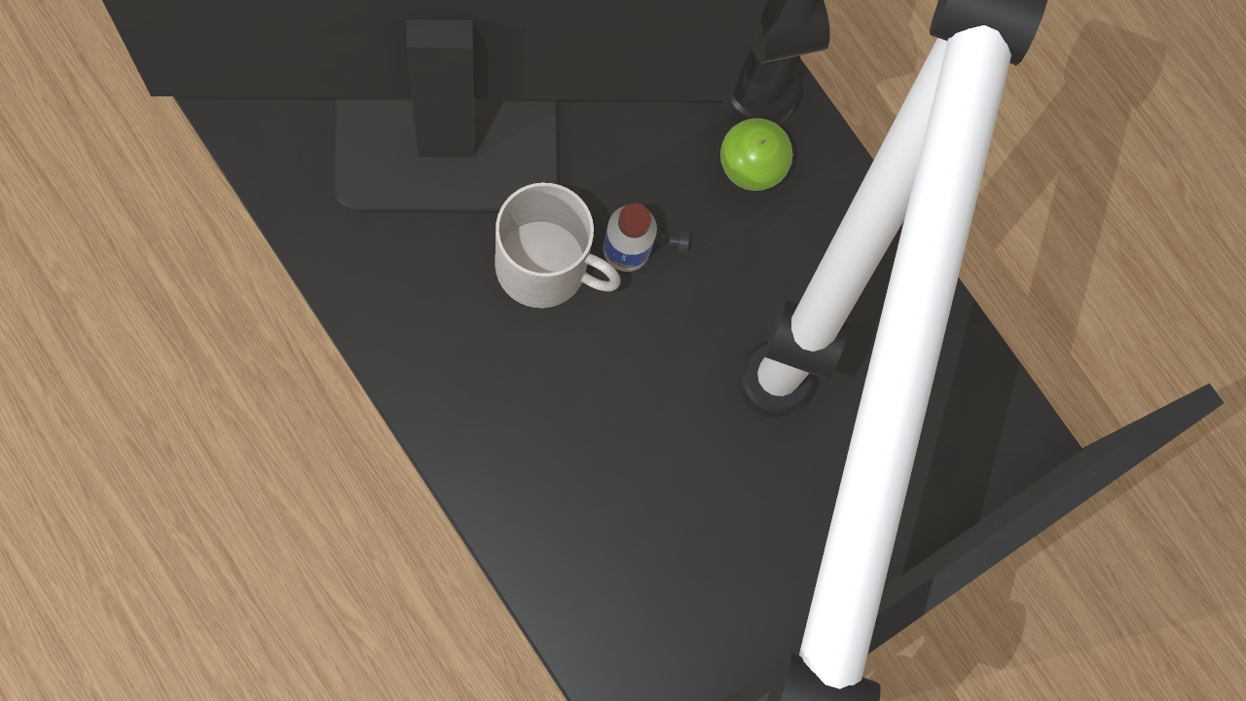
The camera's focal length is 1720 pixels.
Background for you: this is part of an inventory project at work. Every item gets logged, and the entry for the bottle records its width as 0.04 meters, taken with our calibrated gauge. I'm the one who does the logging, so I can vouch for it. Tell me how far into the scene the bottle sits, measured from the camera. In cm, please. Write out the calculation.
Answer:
Actual size ≈ 4.0 cm, as given
Endpoints: (607, 231), (653, 243)
Size in pixels = √((653 − 607)² + (243 − 231)²) = 48 px
Depth = focal length × actual size / size in pixels = 1720 × 4.0 / 48 = 143.3 cm
